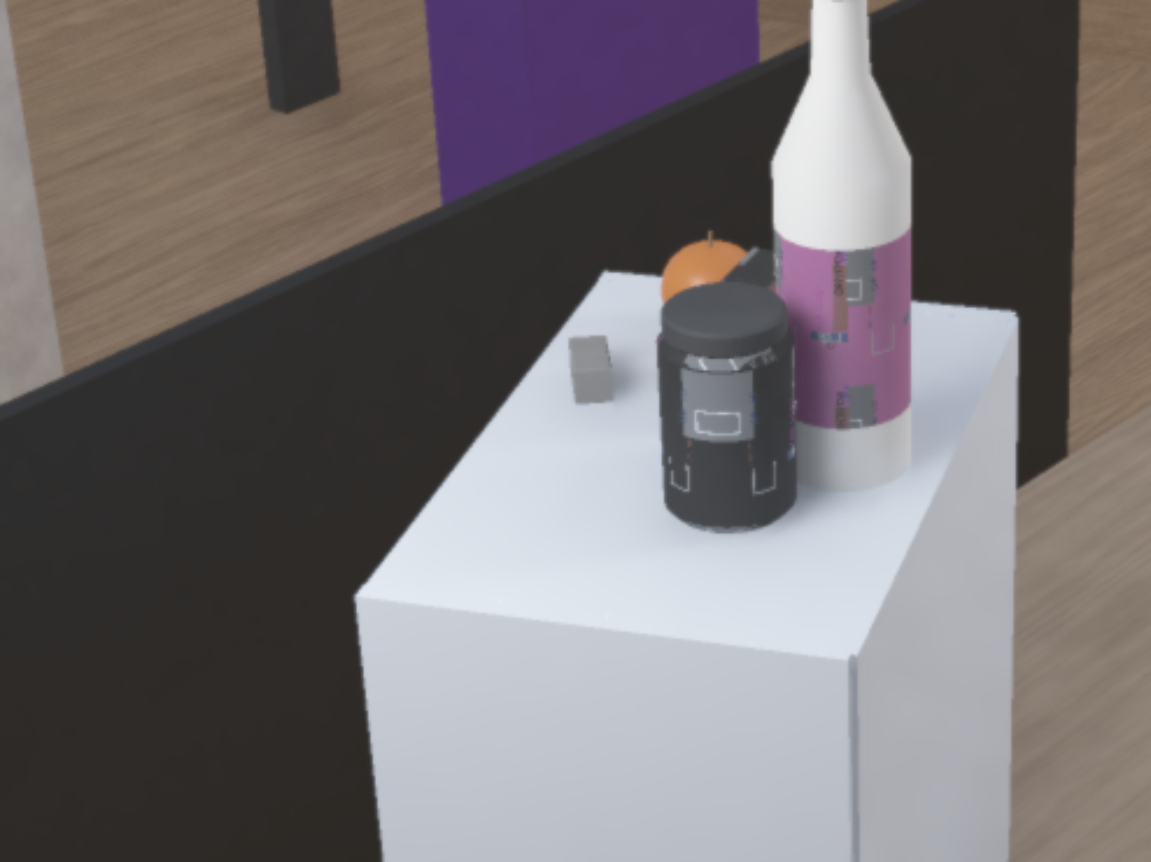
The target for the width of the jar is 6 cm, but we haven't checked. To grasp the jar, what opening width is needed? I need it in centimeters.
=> about 7 cm
